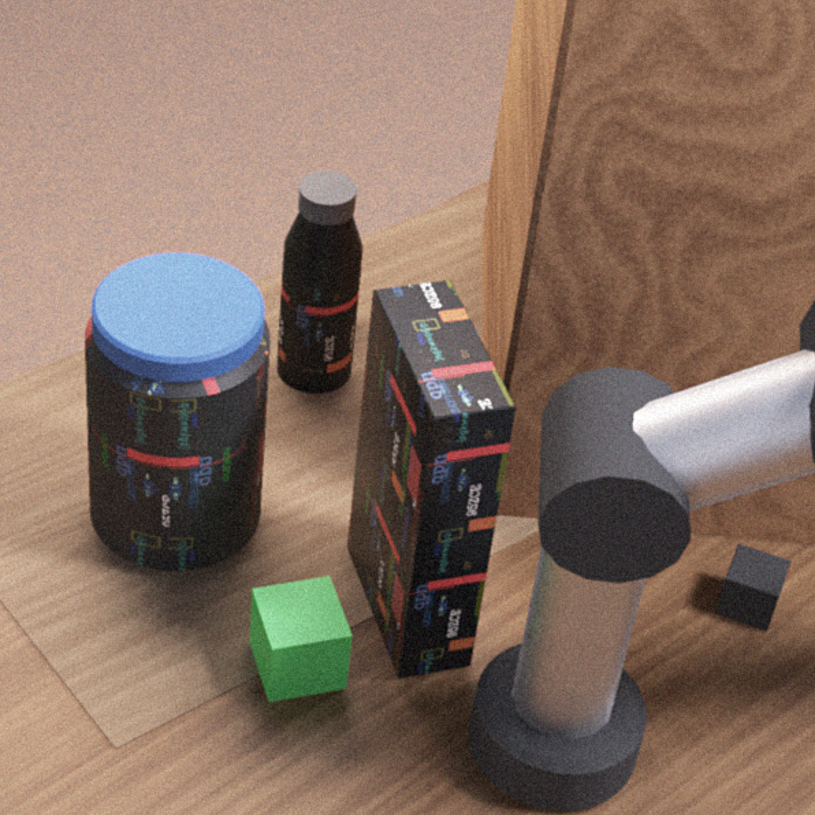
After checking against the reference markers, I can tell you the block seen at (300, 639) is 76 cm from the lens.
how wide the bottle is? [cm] 3.5 centimetres.
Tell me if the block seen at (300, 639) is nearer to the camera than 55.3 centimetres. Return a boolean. False
